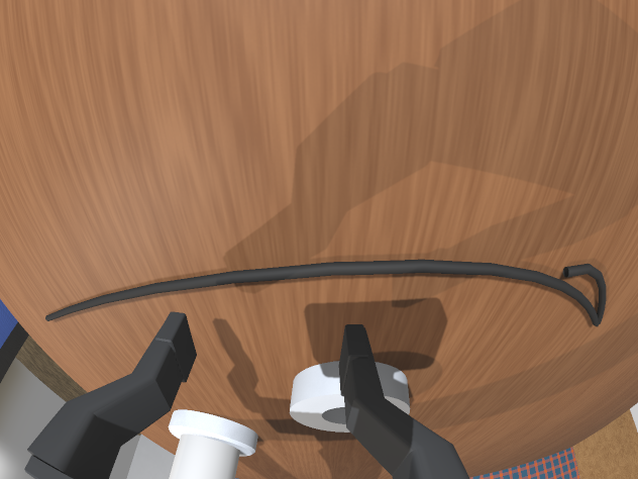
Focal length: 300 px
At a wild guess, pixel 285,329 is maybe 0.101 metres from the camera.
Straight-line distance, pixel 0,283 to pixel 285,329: 0.249 metres.
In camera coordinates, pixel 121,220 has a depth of 0.1 metres.
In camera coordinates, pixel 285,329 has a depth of 0.132 metres.
